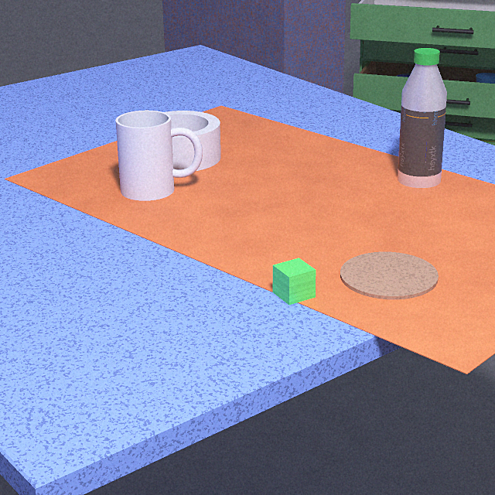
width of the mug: 10 cm
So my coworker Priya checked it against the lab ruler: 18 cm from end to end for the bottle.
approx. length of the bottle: 18 cm
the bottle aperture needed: 6 cm
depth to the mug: 133 cm
